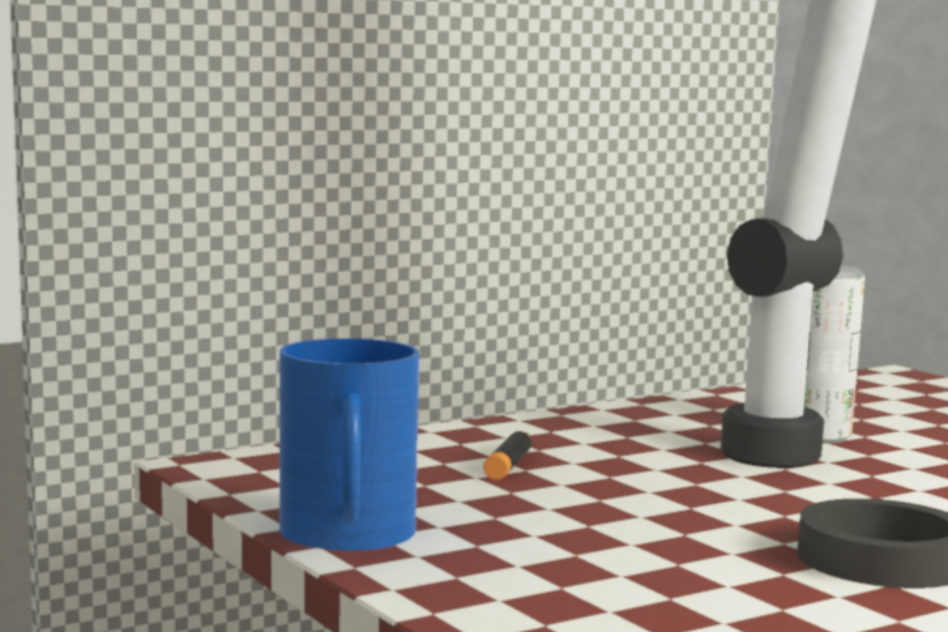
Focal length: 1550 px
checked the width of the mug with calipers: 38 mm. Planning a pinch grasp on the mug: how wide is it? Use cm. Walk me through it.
Real span = 3.8 cm (your figure)
No estimate is needed, so the answer is 3.8 cm.
